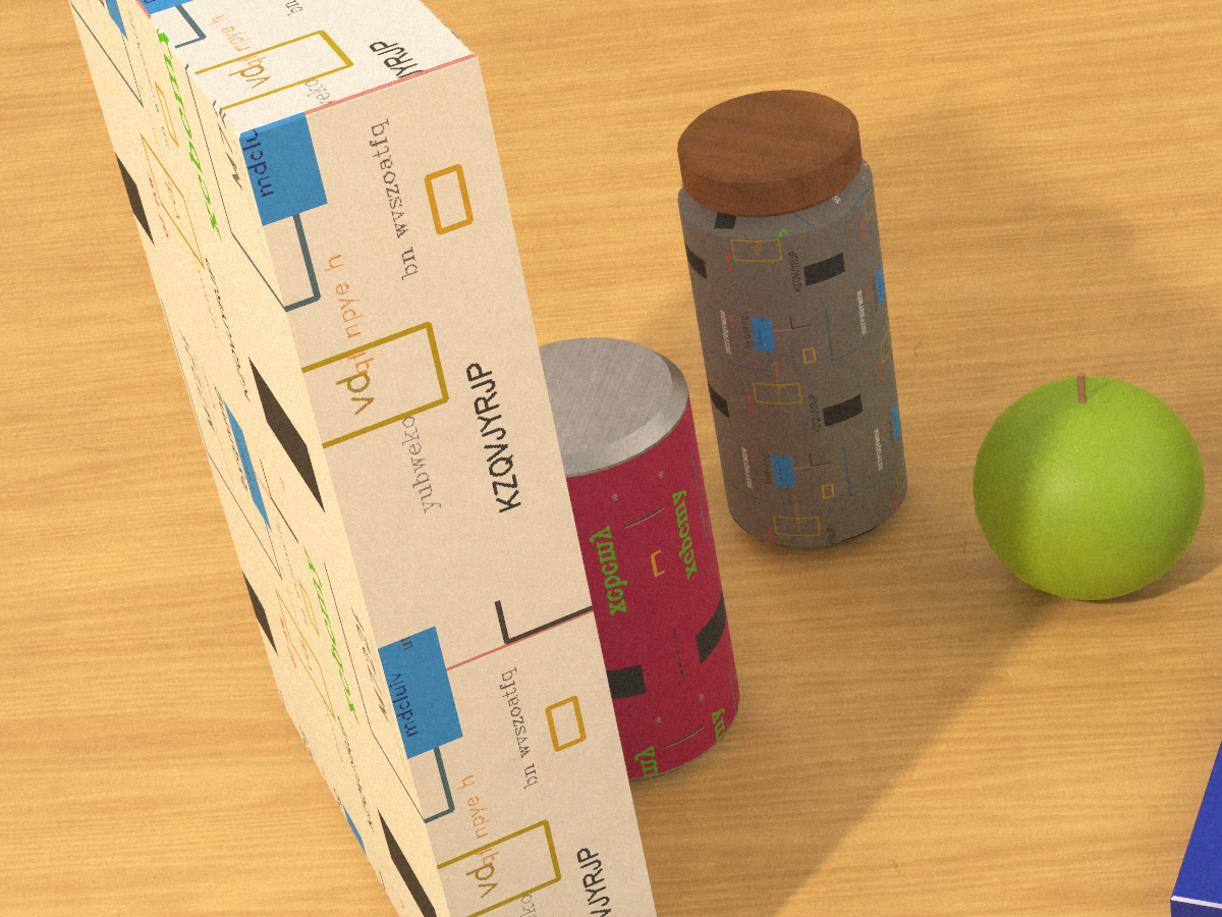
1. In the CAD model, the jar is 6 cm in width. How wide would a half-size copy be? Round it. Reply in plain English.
Going by the figure you gave, it's 3 cm.
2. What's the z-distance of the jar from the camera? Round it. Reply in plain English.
The camera is 81 cm from the jar.
